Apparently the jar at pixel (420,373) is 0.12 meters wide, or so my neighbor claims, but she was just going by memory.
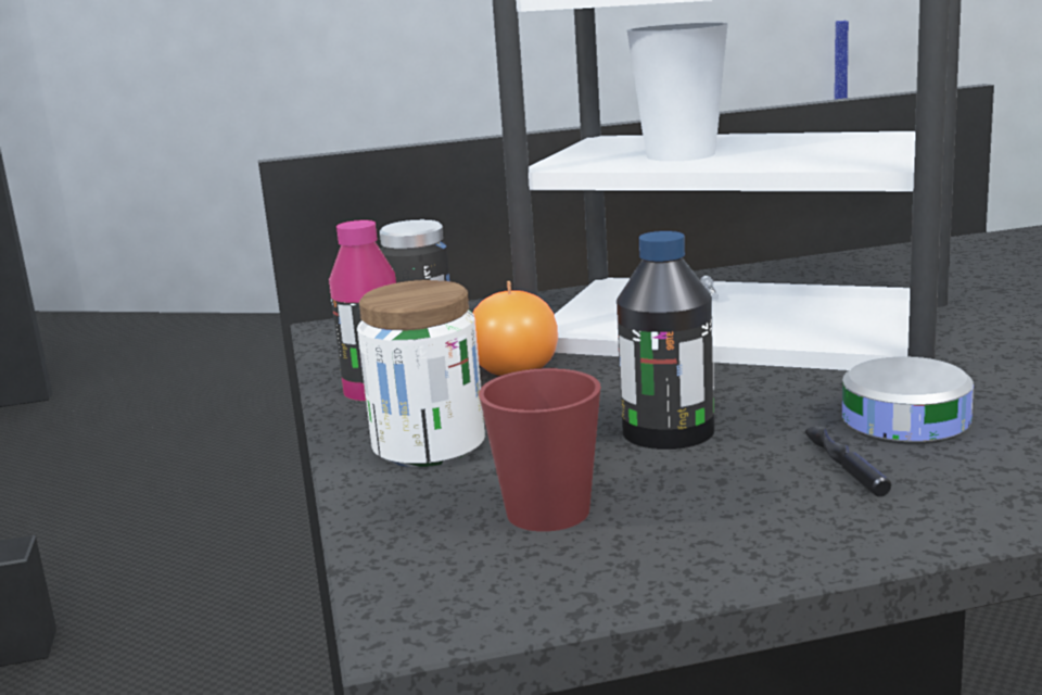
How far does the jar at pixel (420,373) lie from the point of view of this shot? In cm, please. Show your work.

Physical span ≈ 7.7 cm
Endpoints: (364, 378), (478, 368)
Span in the image = sqrt((478 - 364)^2 + (378 - 368)^2) = 114 px
Focal length ≈ 1160 px
Depth = focal length * physical span / span in the image = 1160 * 7.7 / 114 = 78.4 cm
